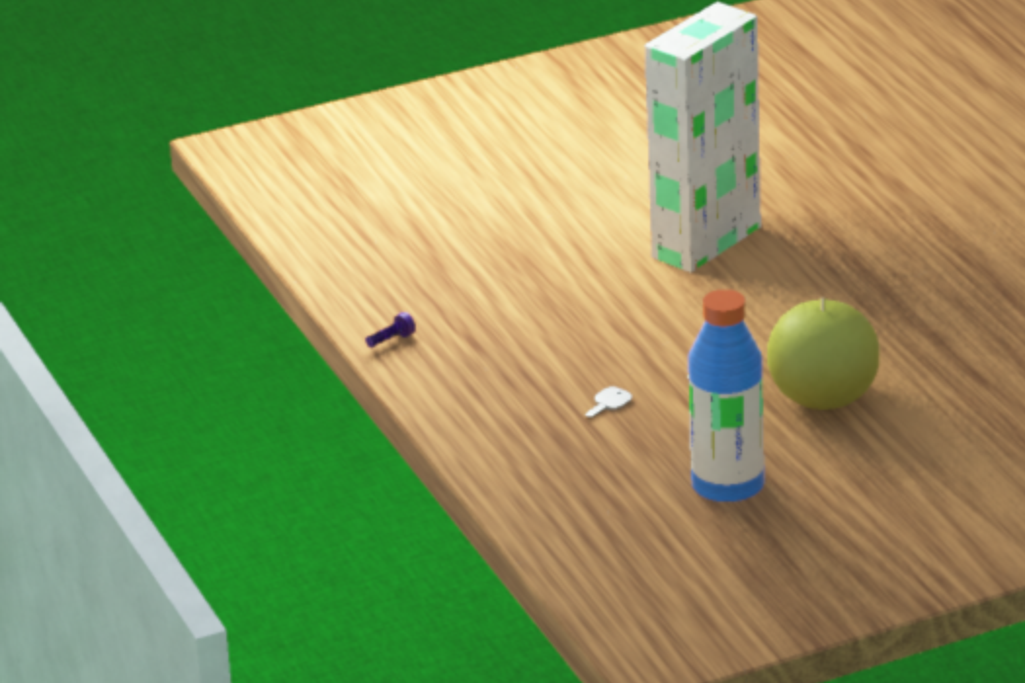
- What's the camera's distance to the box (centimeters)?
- Approx. 338 centimetres.
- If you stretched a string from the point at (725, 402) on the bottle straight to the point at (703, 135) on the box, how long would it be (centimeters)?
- Approx. 35 centimetres.
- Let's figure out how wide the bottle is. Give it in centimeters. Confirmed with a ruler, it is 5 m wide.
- That 5 m doesn't fit this picture. I'd estimate 5 centimetres.
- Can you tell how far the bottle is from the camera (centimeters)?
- Approx. 310 centimetres.
